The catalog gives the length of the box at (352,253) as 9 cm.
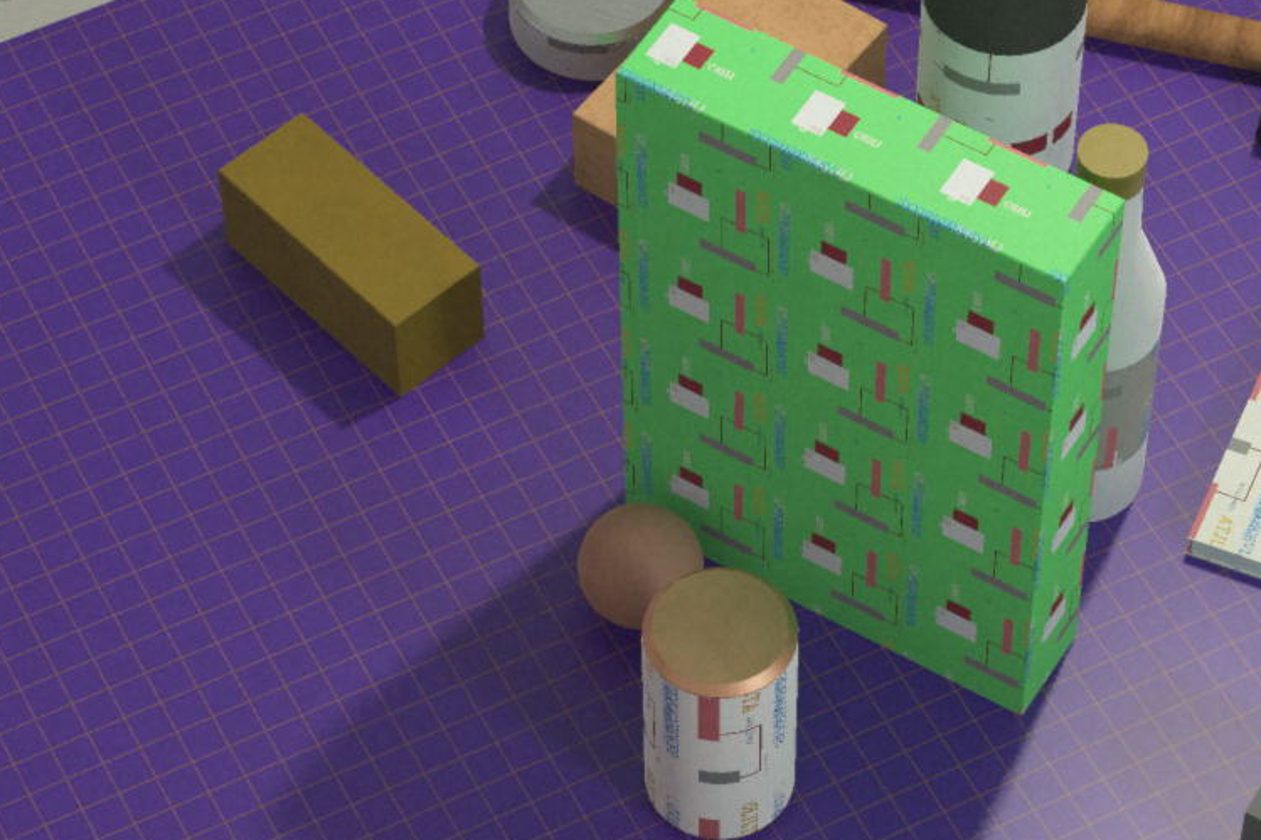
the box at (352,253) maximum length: 9 cm
